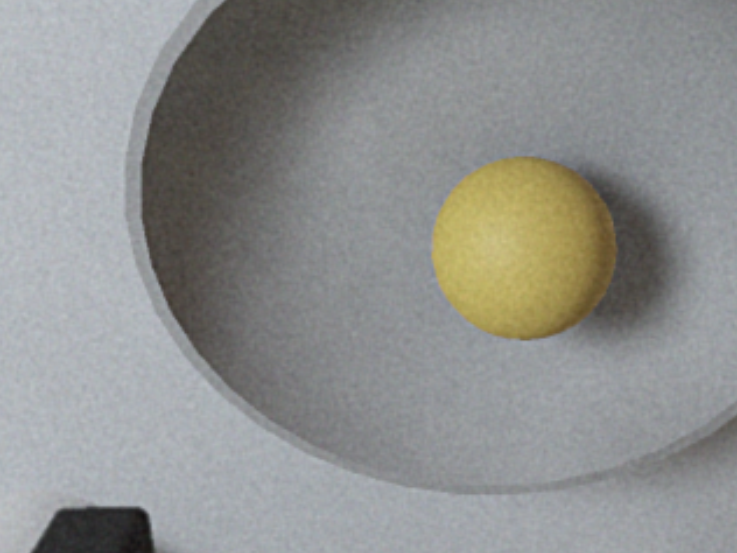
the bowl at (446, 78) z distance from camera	20.4 cm
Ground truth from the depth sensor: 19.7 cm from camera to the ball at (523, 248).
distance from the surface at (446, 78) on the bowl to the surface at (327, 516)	14.2 cm
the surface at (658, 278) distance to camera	23.5 cm
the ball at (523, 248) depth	19.7 cm
